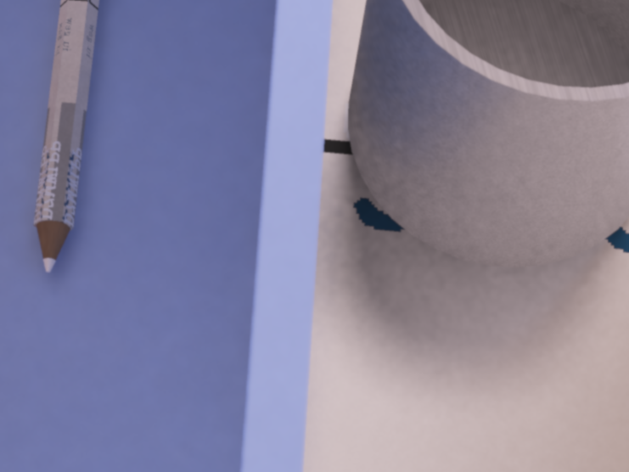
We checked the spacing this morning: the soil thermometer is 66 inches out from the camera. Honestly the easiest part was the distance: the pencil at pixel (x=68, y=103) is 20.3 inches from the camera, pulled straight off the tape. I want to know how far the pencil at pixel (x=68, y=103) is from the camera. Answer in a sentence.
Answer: The depth is 20.3 inches.
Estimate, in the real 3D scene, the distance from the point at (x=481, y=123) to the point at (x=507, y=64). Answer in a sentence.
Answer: I get 3.9 inches.
